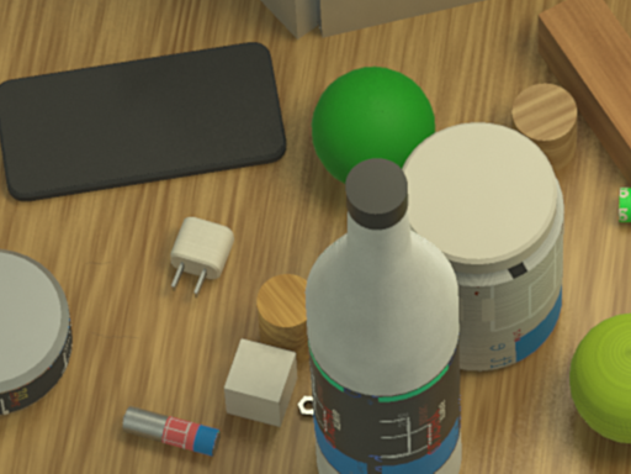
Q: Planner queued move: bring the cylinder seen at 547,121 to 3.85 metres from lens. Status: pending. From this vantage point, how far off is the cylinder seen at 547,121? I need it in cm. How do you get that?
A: True size ≈ 4.1 cm
Endpoints: (522, 91), (575, 146)
Apparent size = √((575 - 522)² + (146 - 91)²) = 76 px
Focal length ≈ 5670 px
Distance = focal length · true size / apparent size = 5670 · 4.1 / 76 = 305.9 cm
